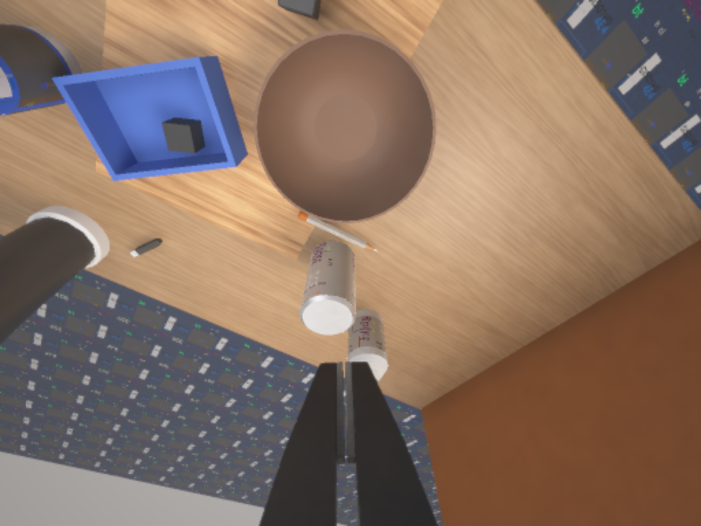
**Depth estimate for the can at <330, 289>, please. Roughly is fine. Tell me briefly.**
I'd estimate 34cm.

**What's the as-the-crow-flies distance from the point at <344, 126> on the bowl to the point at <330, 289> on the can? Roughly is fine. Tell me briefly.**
Somewhere around 18cm.

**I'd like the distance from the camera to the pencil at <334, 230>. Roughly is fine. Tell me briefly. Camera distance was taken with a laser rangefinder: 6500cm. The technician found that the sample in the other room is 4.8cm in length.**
It looks closer to 40cm, so I'd double-check that 6500cm.

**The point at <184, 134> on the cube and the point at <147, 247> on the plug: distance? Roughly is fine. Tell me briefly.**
approx 19cm

